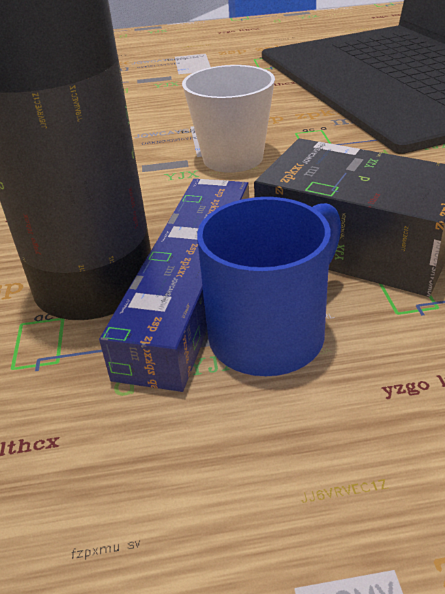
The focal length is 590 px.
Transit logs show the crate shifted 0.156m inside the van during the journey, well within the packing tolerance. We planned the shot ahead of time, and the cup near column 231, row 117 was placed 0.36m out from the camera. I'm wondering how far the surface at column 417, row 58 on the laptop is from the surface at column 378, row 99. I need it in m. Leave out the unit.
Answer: 0.103
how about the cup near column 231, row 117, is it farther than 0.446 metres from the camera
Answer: No
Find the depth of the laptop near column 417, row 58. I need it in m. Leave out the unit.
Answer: 0.516
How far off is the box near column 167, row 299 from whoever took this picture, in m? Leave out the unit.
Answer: 0.253
